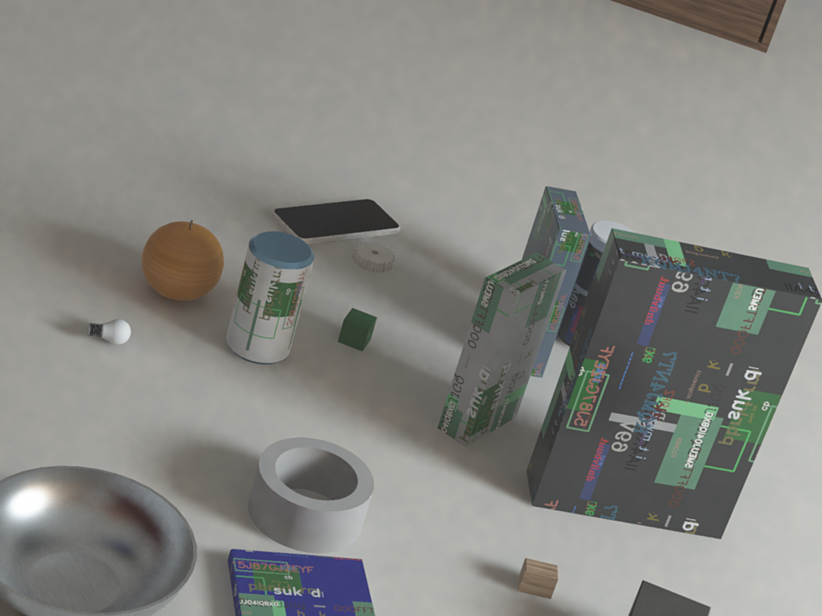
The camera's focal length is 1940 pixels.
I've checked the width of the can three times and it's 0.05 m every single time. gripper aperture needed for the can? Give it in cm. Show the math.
Actual size ≈ 5.0 cm (as stated)
So the width is 5.0 cm.
